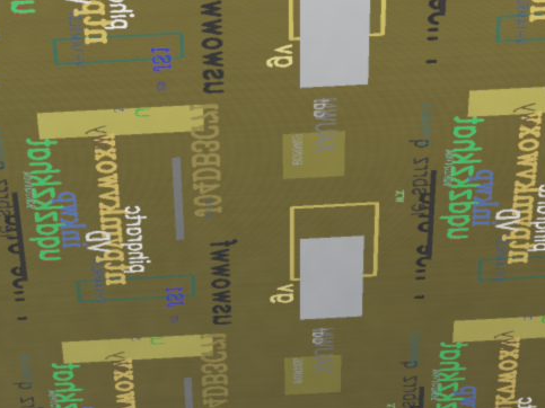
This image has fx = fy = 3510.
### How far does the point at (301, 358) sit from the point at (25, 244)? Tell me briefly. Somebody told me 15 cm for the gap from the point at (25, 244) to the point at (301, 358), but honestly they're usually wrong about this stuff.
My estimate is 10.9 cm.

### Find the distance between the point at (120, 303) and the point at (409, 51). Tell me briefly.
Estimated: 14.7 cm.

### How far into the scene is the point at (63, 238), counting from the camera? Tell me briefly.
Roughly 102.7 cm from the viewpoint.

